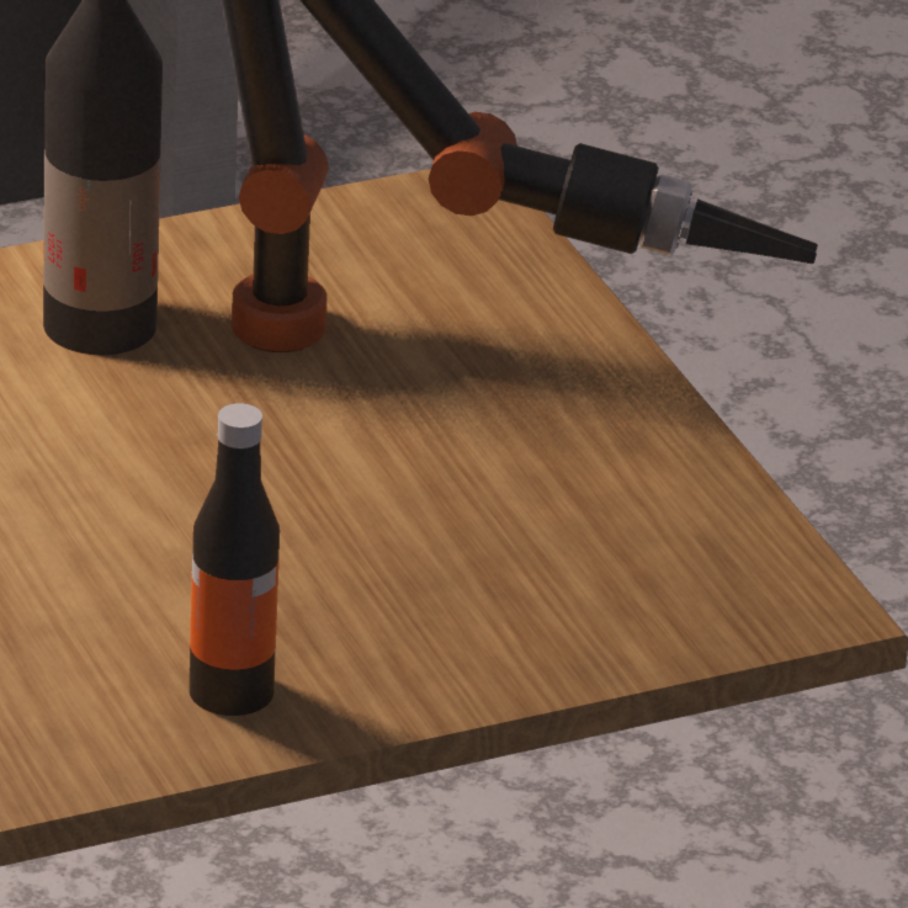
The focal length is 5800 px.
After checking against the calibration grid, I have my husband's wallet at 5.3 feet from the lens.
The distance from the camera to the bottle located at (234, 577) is 13.1 feet.
